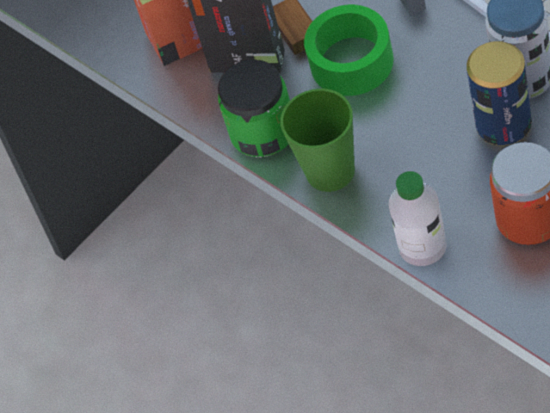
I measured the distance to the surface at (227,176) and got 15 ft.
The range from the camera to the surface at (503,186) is 10 ft.
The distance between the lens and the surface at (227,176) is 15 ft.
